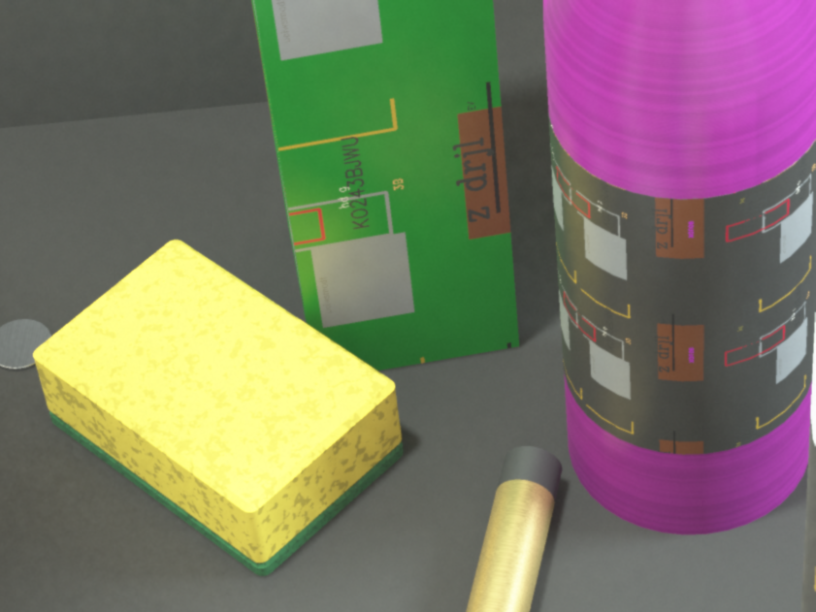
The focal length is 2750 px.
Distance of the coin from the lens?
93.4 centimeters

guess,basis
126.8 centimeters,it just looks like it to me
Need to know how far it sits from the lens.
93.4 centimeters

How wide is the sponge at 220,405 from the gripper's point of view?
7.3 centimeters

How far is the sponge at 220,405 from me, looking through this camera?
86 centimeters

